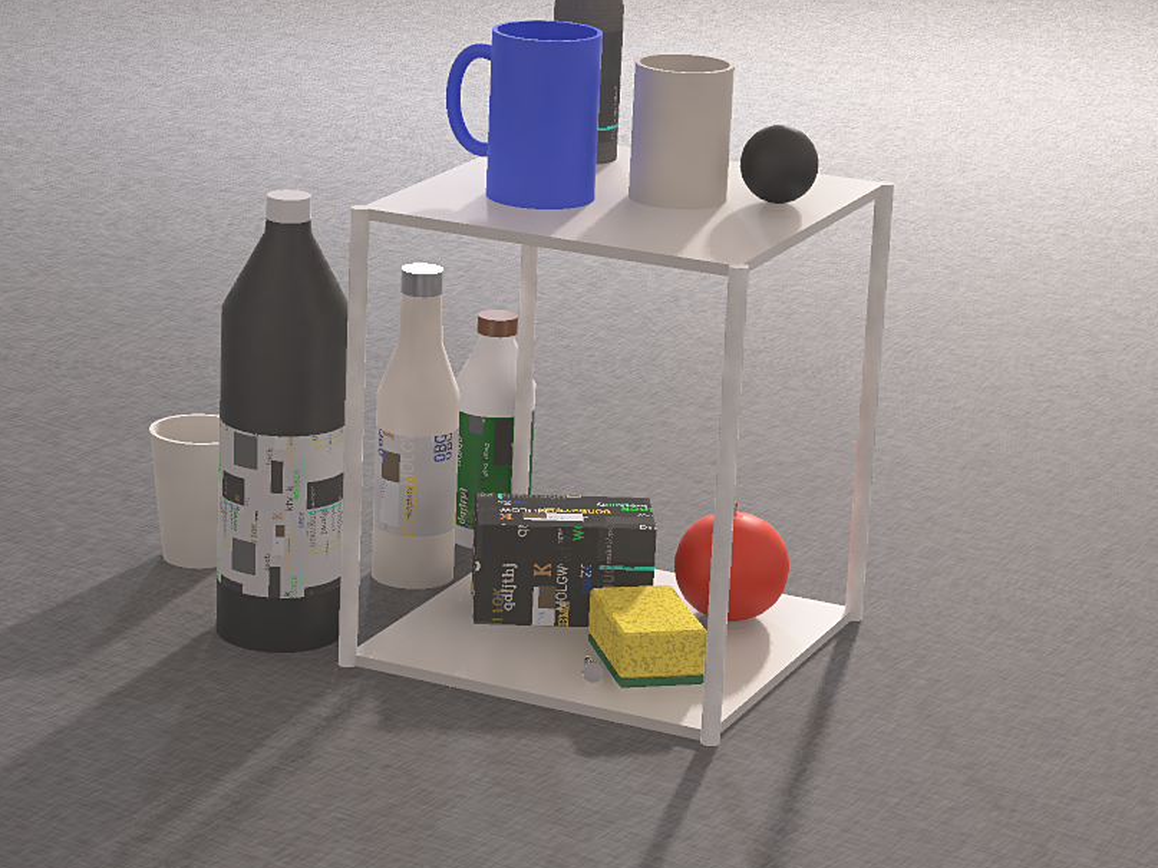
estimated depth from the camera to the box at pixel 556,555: 8 ft.
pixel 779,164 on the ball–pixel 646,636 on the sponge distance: 1 ft.
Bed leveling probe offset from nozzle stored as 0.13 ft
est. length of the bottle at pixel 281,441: 1 ft.
